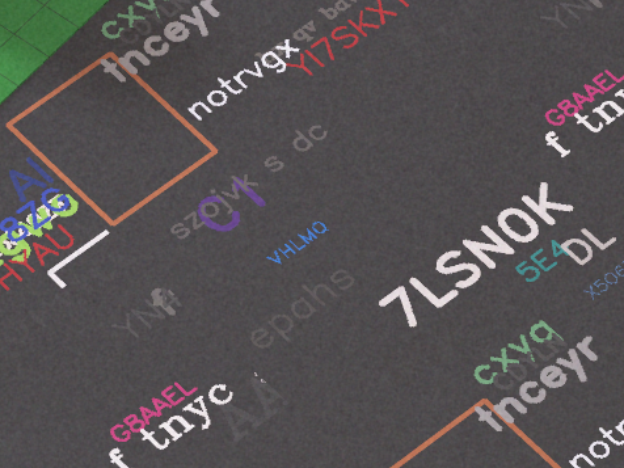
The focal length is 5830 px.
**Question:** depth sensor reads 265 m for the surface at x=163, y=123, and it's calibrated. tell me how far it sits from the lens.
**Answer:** I think there's been a mix-up: it looks like 265 cm, not 265 m.

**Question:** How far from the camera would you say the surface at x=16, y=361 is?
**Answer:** about 258 cm

